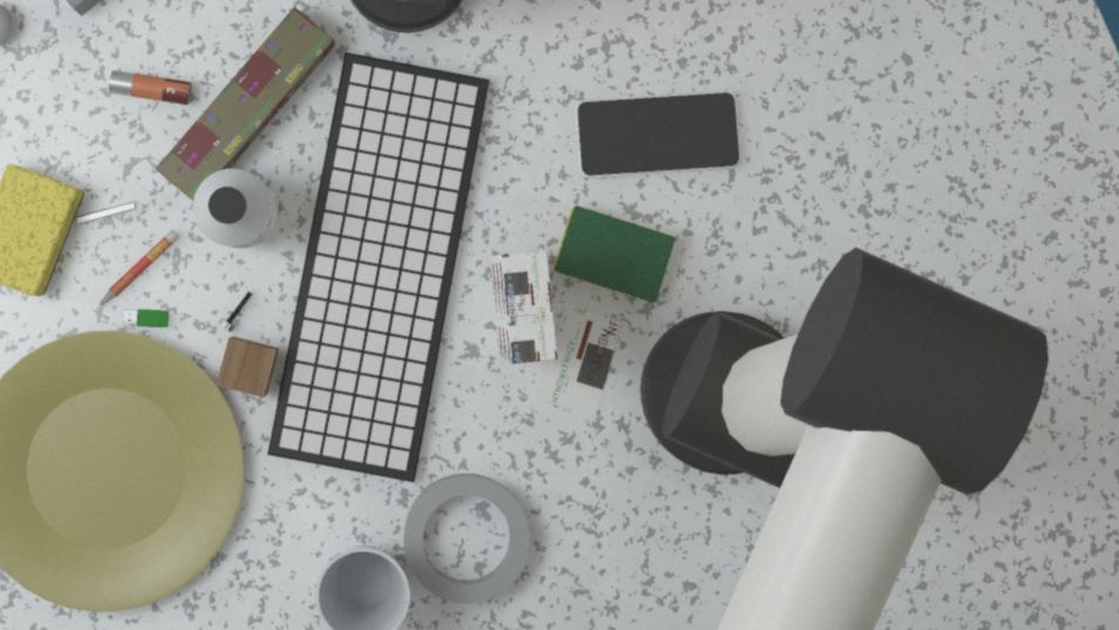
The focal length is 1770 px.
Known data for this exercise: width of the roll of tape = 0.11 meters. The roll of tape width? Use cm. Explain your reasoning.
Actual span: about 11.0 cm (your figure)
There's nothing to calculate: the width is 11.0 cm.
